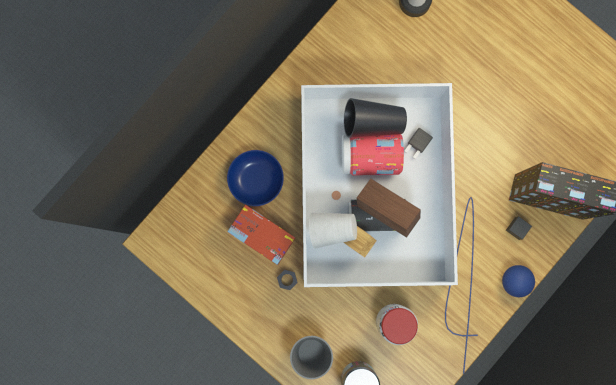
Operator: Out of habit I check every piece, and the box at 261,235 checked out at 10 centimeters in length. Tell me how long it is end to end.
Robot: 10 centimeters
